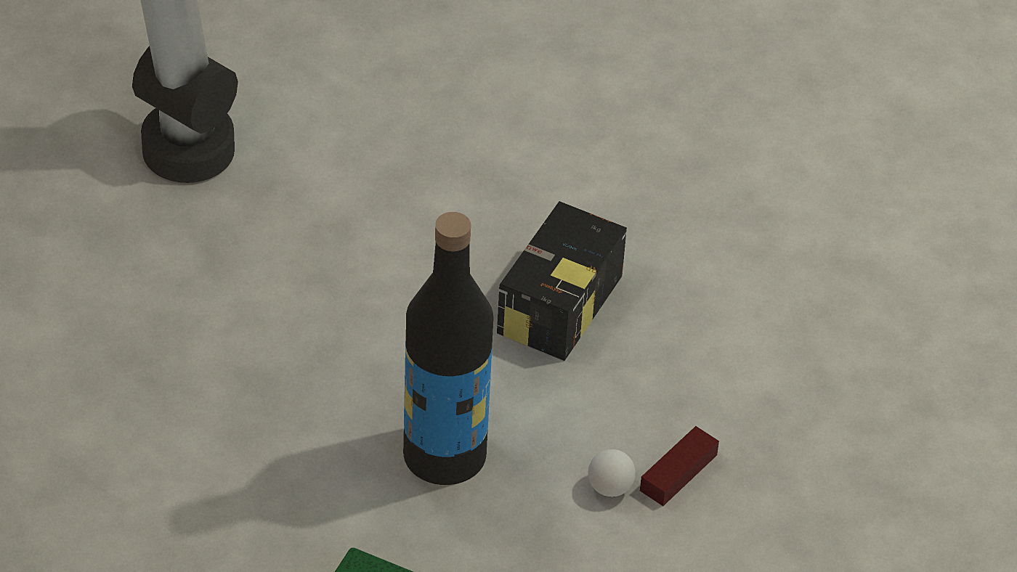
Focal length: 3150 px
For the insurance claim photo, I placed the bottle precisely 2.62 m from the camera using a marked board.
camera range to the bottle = 2.62 m
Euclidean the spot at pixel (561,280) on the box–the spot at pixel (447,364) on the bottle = 0.23 m
